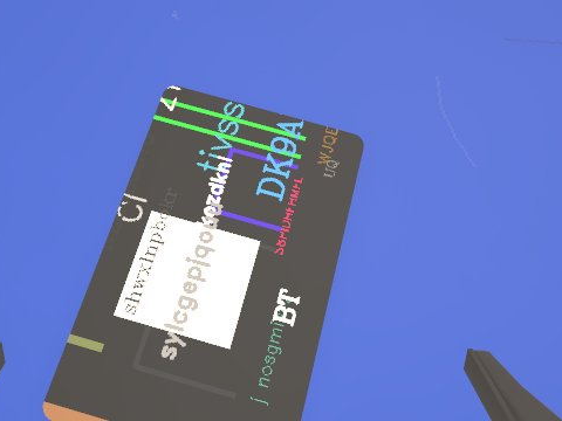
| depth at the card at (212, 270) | 13.5 centimeters. |
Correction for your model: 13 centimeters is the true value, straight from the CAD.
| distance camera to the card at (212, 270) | 13 centimeters. |
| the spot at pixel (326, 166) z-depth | 14.2 centimeters. |
